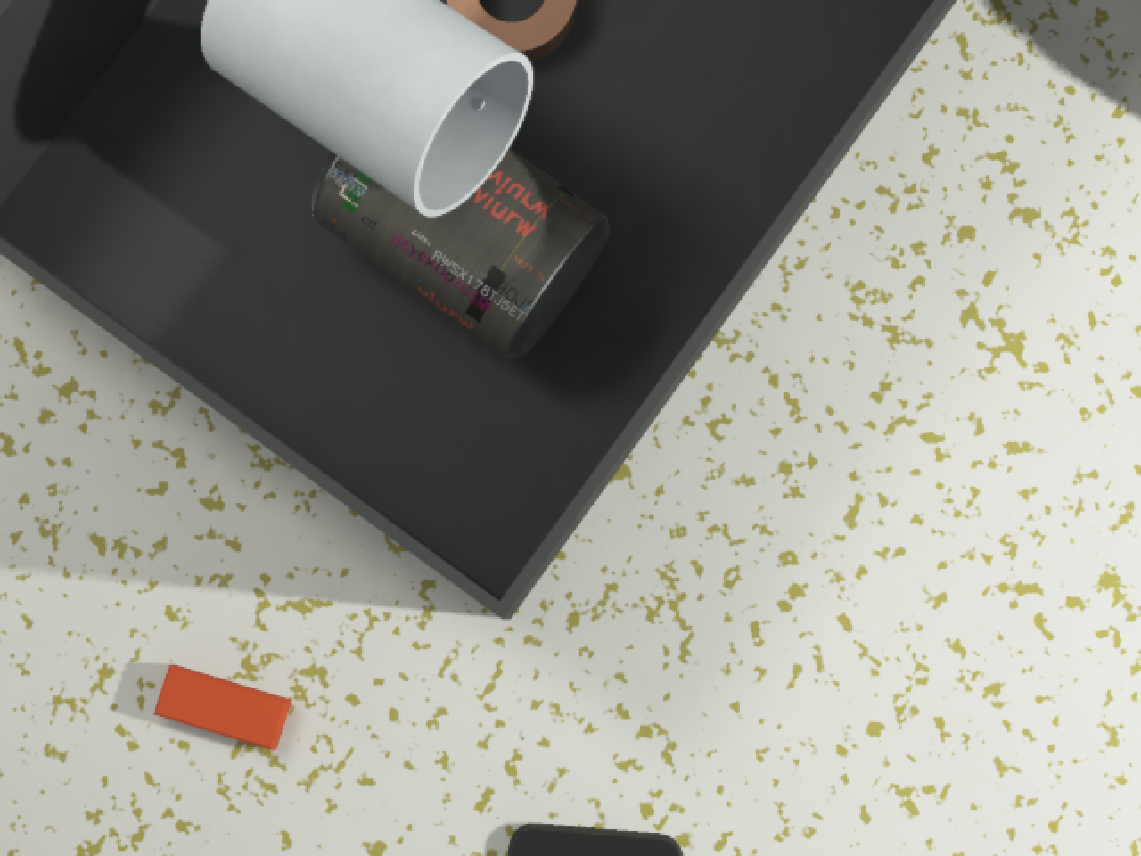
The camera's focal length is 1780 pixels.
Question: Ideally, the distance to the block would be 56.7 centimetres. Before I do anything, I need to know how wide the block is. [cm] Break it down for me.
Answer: Distance from the camera ≈ 76.9 cm
Edges: (215, 731), (230, 681)
Apparent span = sqrt((230 - 215)^2 + (731 - 681)^2) = 52 px
True span = distance from the camera * apparent span / focal length = 76.9 * 52 / 1780 = 2.2 cm
